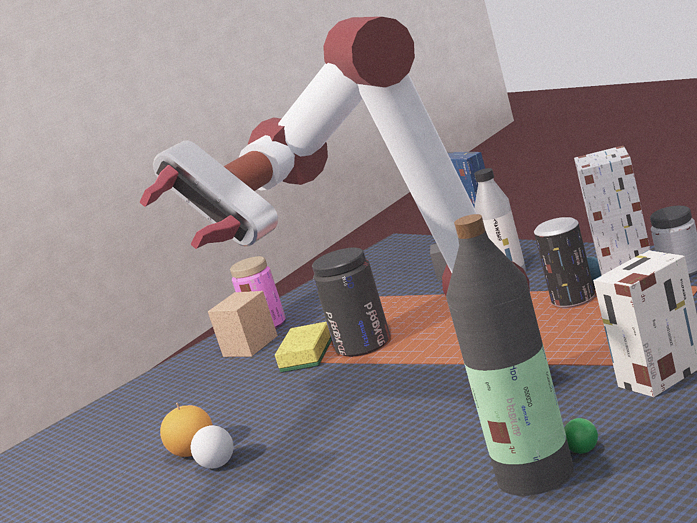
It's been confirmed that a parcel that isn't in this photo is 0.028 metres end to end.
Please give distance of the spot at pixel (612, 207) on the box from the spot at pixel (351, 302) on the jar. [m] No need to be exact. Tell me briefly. Straight line: 0.4 metres.
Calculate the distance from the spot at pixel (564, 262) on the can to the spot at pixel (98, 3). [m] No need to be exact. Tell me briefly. About 3.2 metres.
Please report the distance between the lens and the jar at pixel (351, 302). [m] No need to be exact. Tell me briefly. Looks like 1.8 metres.
